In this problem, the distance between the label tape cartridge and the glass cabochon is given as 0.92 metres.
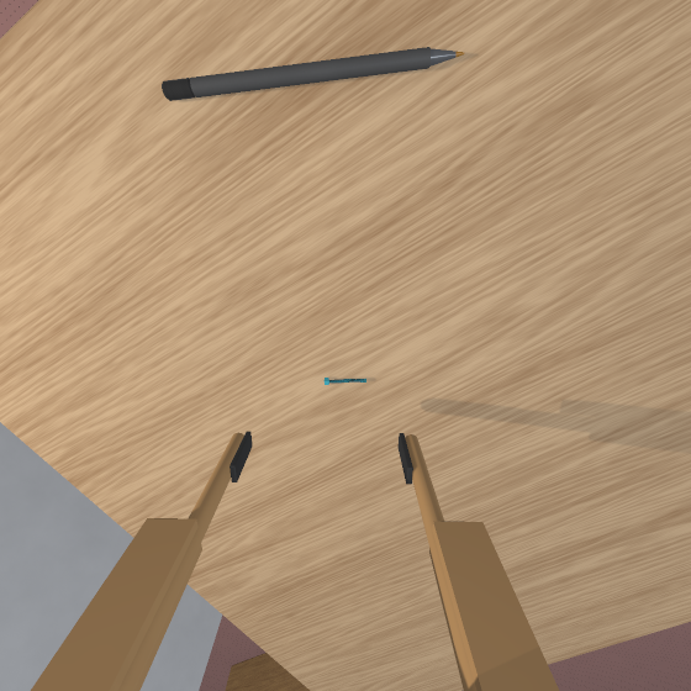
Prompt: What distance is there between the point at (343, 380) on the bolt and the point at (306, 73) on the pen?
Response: 0.162 metres

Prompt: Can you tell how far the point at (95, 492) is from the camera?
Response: 0.256 metres

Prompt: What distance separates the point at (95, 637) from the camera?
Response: 0.08 metres

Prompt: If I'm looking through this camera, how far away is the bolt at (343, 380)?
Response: 0.215 metres

